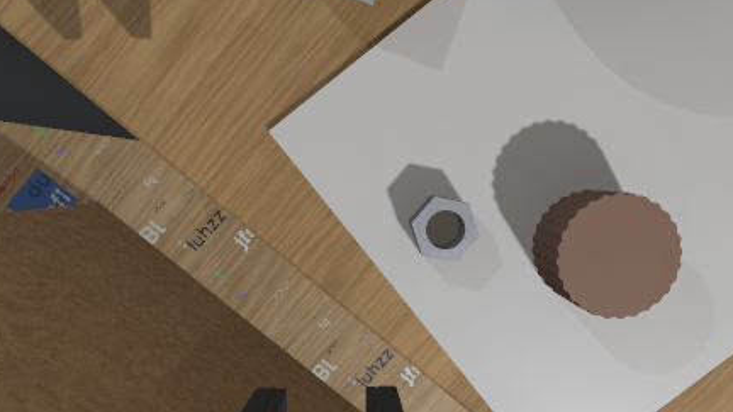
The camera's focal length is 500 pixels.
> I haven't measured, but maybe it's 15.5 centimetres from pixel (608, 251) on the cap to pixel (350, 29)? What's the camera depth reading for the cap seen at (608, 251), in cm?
19.5 centimetres.
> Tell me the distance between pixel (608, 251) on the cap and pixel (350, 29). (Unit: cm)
I'd say 14.1 centimetres.
